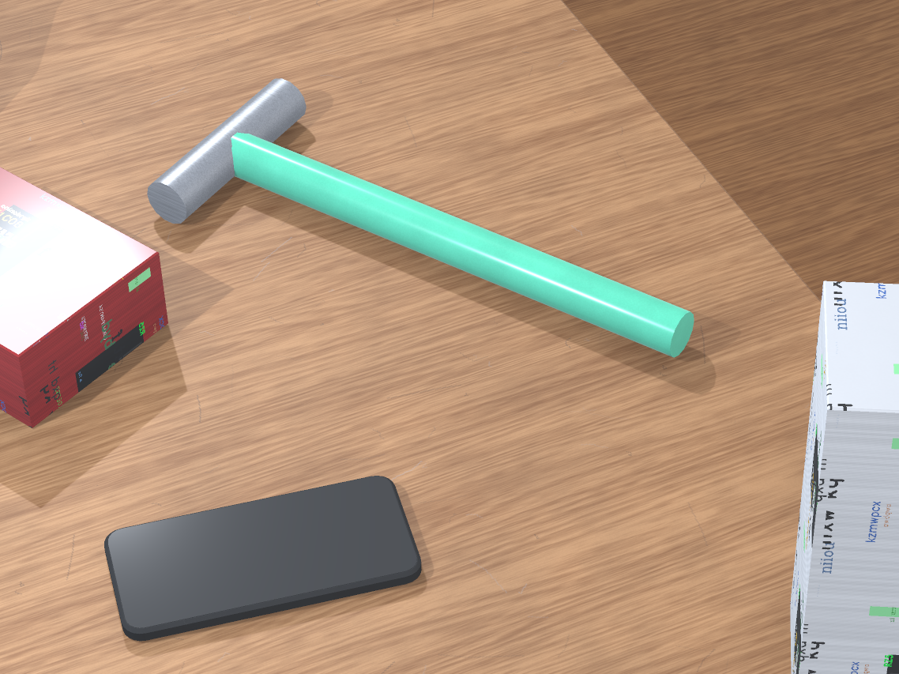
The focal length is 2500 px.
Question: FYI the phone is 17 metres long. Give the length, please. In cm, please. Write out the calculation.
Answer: 17 metres can't be right, so I'll go by the picture.
Distance from the camera: about 116.6 cm
Edge pixels: (113, 588), (407, 524)
Size in the image = sqrt((407 - 113)^2 + (588 - 524)^2) = 301 px
True size = distance from the camera * size in the image / focal length = 116.6 * 301 / 2500 = 14.0 cm
